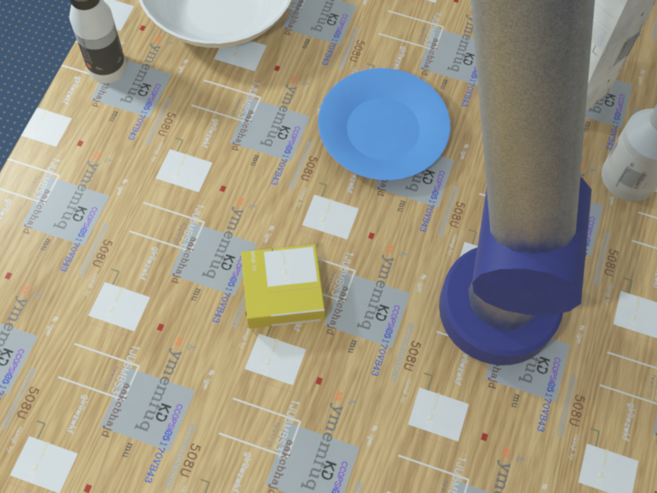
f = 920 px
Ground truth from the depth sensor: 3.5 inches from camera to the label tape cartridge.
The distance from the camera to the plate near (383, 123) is 39.4 inches.
